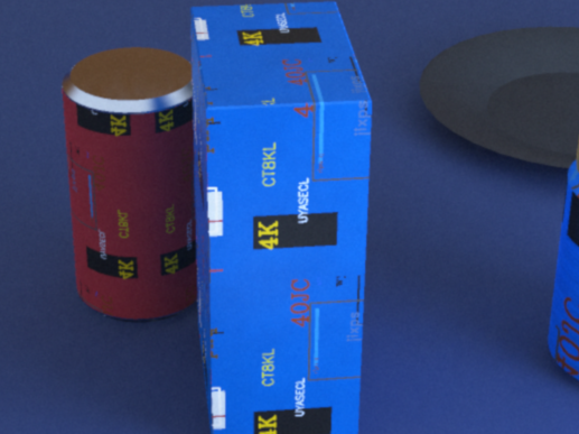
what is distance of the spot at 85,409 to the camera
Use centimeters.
69.6 cm
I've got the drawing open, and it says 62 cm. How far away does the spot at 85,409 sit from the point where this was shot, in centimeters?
62 cm
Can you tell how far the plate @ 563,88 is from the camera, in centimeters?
87.2 cm
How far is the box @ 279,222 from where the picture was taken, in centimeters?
54.7 cm
